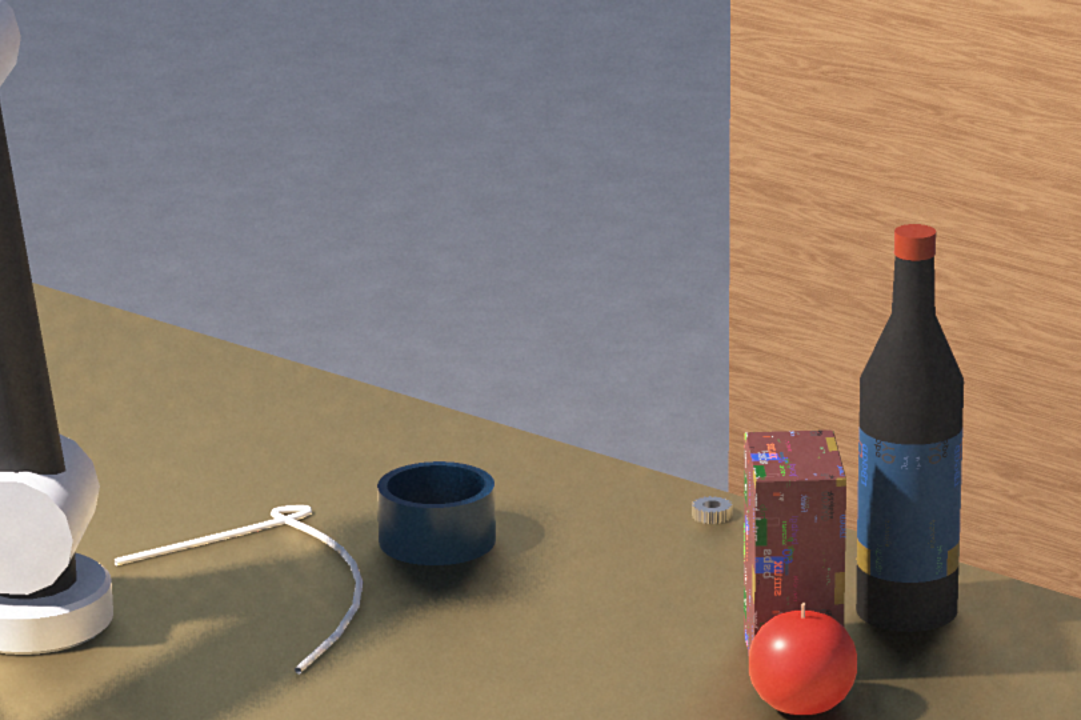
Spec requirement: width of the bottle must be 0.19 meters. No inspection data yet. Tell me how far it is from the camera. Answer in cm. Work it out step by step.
Actual size ≈ 7.5 cm
Endpoints: (858, 426), (961, 429)
Size in the image = sqrt((961 - 858)^2 + (429 - 426)^2) = 103 px
Focal length ≈ 4310 px
Distance = focal length * actual size / size in the image = 4310 * 7.5 / 103 = 313.8 cm
